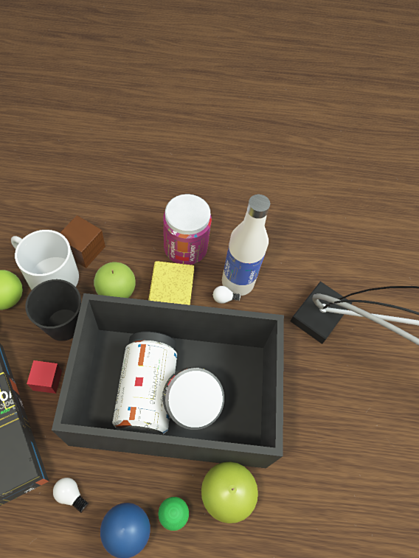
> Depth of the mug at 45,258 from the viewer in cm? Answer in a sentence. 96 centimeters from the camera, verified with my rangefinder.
The distance from the camera to the mug at 45,258 is 96cm.
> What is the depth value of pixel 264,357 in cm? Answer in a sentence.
The z-distance from the camera to pixel 264,357 is 88.5cm.
